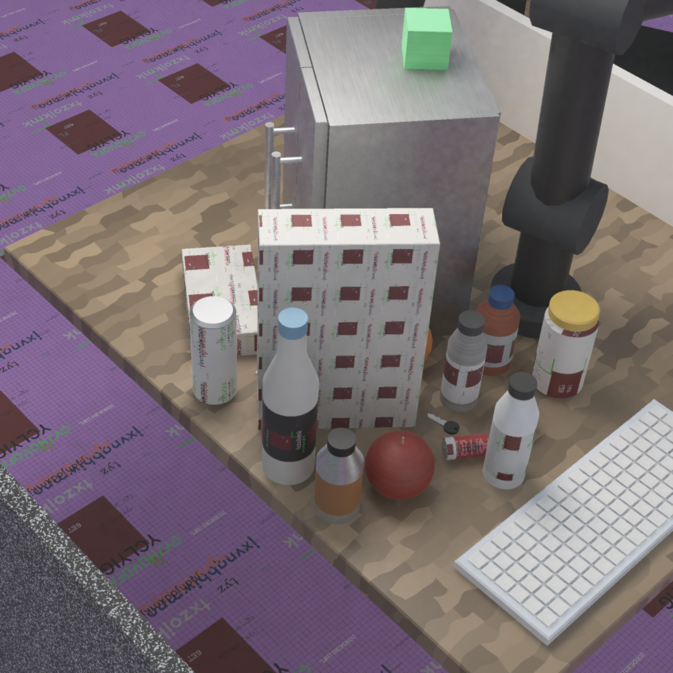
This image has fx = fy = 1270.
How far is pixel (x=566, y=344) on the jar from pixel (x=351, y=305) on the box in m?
0.28 metres
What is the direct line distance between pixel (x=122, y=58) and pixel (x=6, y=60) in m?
0.28 metres
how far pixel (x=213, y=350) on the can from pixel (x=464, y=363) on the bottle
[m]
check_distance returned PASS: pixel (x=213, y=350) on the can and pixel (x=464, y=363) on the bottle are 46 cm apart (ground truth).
0.46 metres
